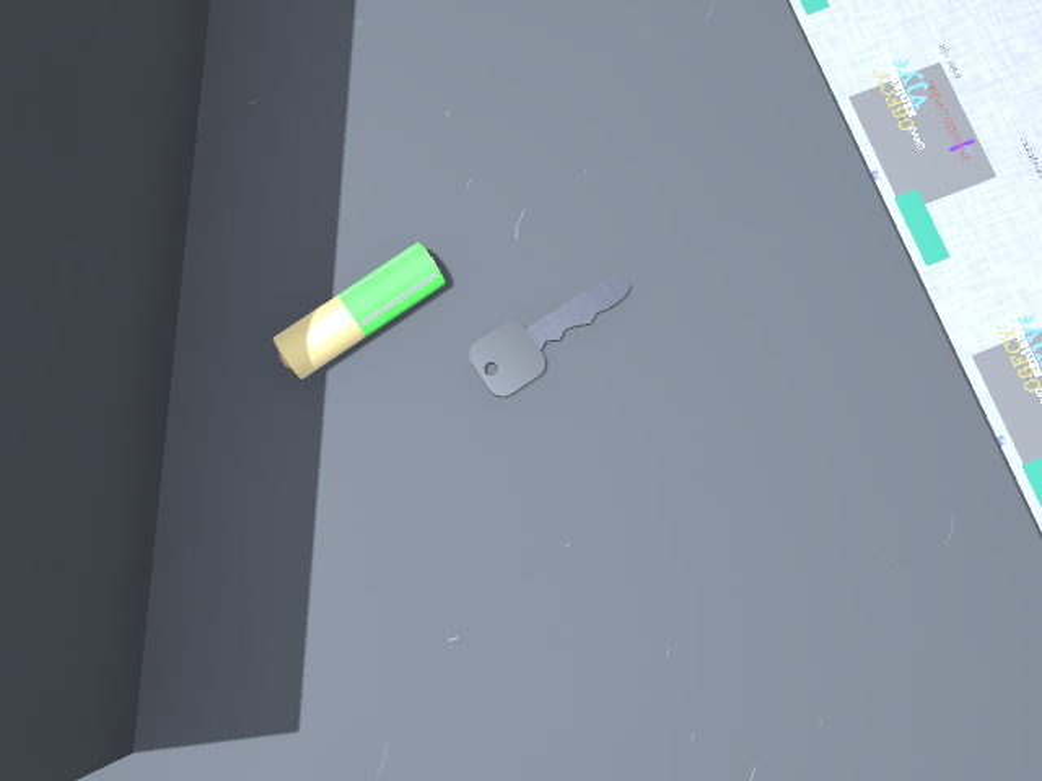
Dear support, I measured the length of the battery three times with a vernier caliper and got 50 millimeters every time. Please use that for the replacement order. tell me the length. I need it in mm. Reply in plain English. The span of the battery along its longest direction is 50 millimeters.
